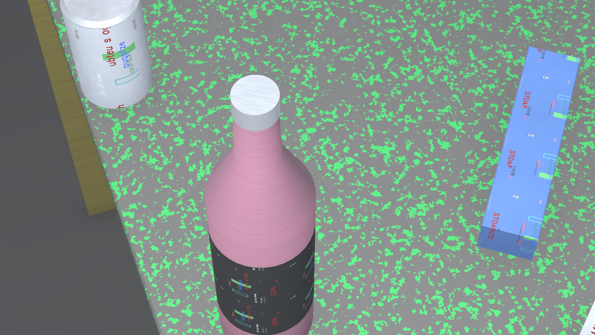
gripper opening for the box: 5 cm.
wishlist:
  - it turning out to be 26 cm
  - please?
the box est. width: 5 cm.
